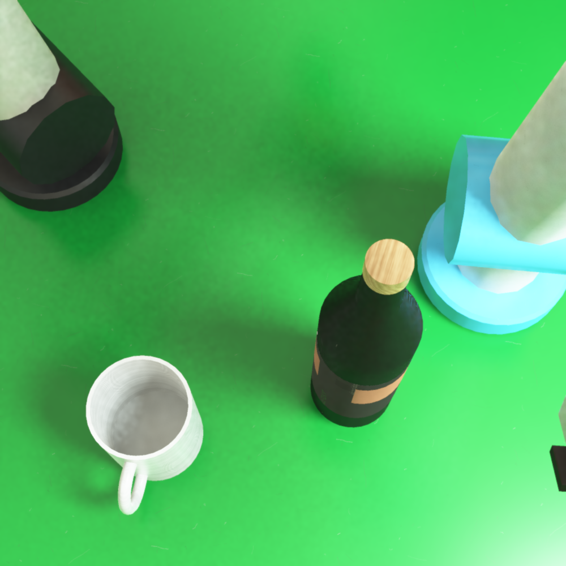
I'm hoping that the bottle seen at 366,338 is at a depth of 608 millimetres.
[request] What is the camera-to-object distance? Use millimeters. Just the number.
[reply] 594
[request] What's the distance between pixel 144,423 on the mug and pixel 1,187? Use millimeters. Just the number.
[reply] 271
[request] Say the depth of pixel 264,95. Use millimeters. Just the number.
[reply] 921
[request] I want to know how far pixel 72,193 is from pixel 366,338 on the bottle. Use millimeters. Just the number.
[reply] 383
